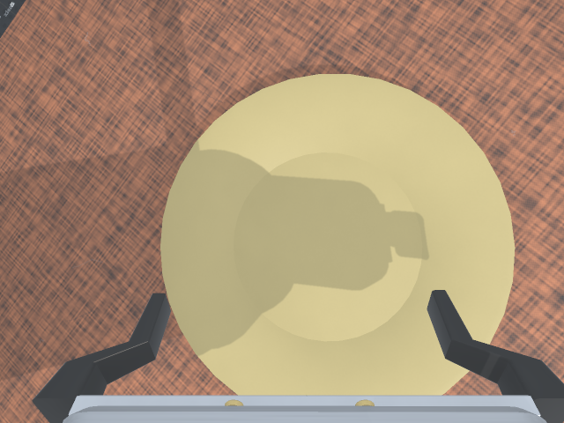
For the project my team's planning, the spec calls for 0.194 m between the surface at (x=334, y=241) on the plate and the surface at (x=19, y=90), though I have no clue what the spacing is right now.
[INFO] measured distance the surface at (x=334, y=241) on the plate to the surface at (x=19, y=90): 0.22 m
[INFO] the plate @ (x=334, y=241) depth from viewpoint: 0.194 m
